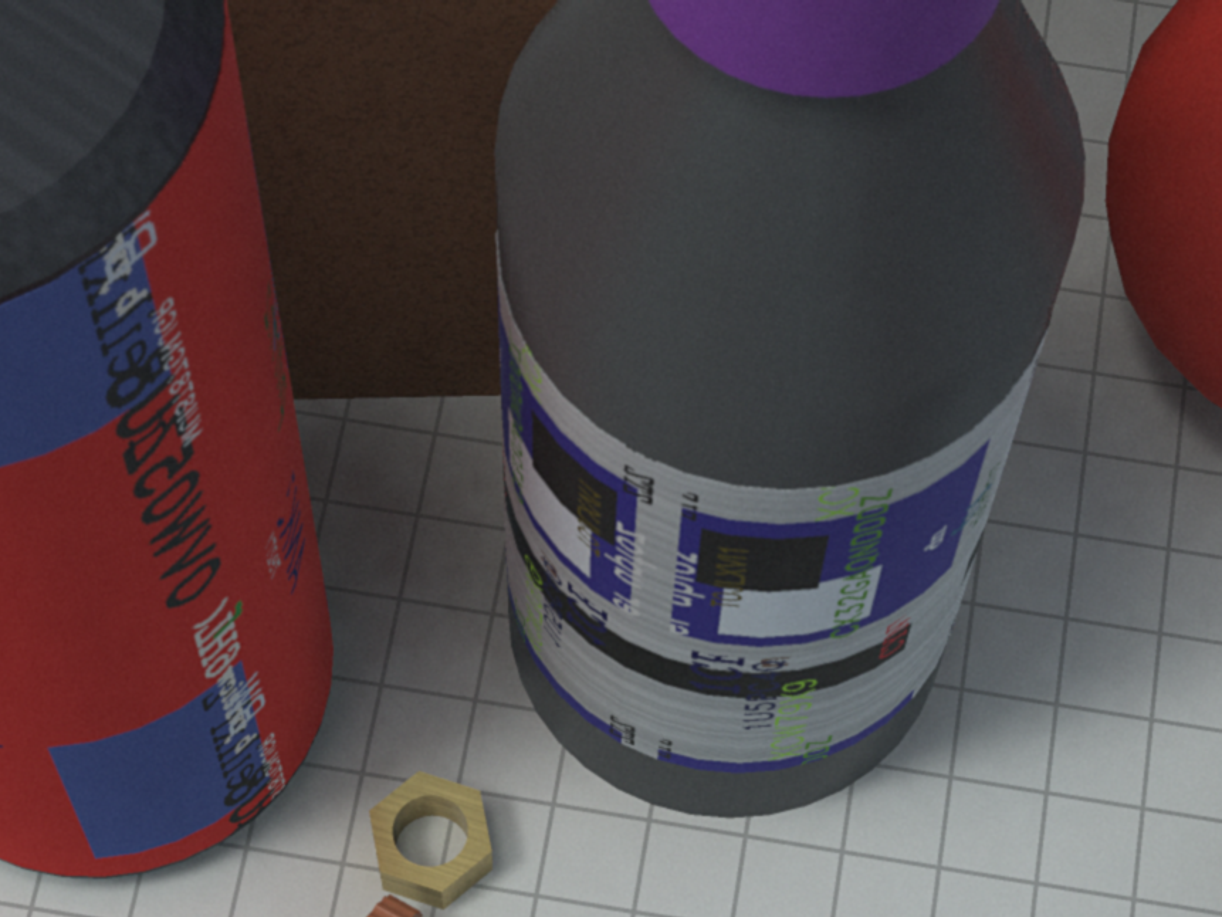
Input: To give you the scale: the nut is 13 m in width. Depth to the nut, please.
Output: 334 millimetres
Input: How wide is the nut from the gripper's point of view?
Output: It looks closer to 13 millimetres, so I'd double-check that 13 m.
